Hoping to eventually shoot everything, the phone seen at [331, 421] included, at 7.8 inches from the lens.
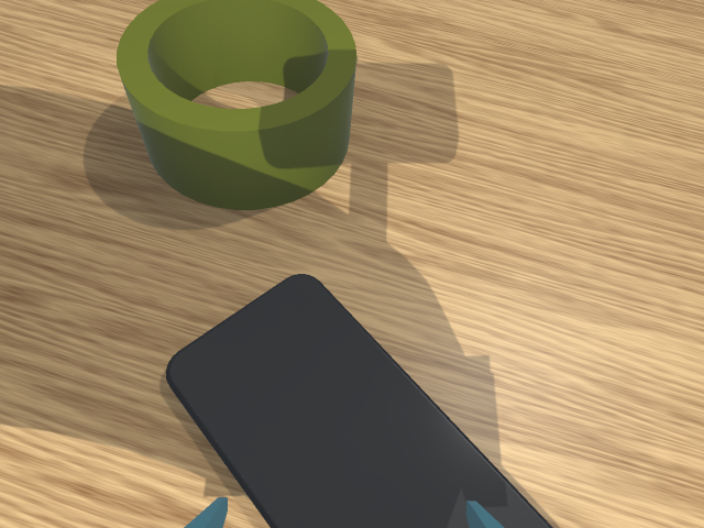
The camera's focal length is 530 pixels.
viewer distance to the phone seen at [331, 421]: 7.3 inches.
